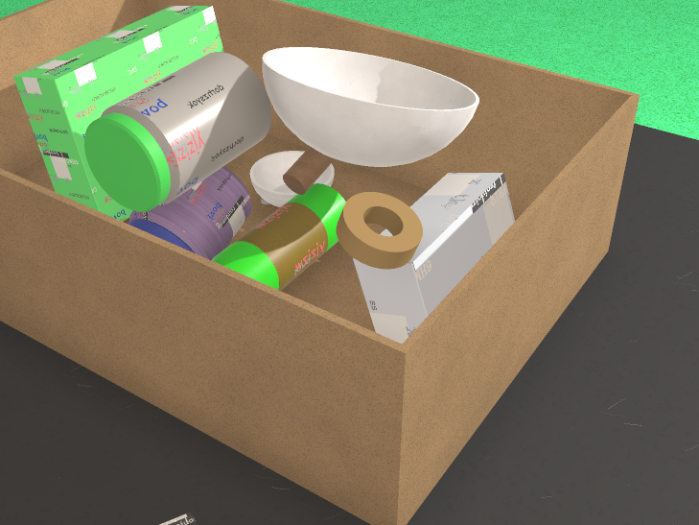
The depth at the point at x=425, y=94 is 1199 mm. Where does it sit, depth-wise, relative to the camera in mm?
1199
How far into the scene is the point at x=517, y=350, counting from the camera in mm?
1012
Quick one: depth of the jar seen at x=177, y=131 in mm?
984
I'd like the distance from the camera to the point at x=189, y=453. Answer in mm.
953
